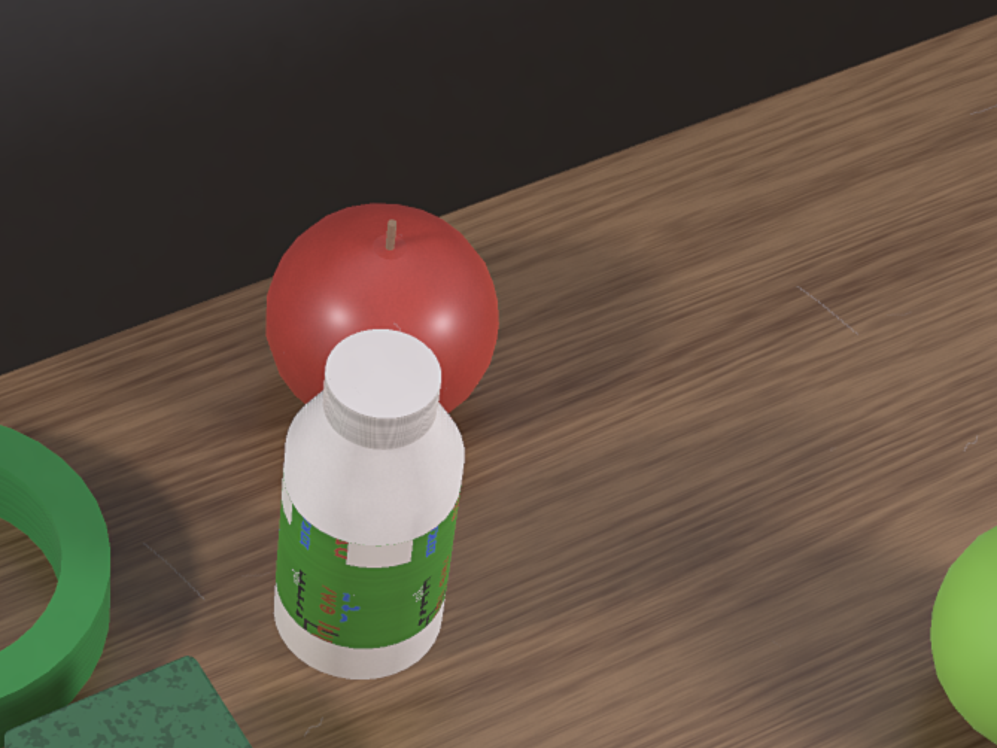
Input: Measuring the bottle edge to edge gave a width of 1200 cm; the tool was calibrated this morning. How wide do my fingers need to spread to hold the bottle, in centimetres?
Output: I think there's been a mix-up: it looks like 5 cm, not 1200 cm.
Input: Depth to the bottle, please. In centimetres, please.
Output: 86 cm
